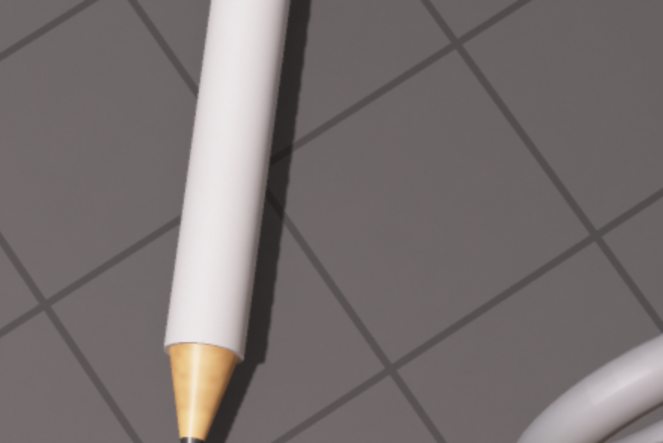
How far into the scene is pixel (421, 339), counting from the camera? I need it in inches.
27.1 inches.
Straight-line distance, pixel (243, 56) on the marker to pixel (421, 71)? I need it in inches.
1.4 inches.
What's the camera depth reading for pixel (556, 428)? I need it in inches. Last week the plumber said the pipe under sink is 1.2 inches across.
23.8 inches.
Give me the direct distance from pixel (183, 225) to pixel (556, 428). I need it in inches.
4.1 inches.
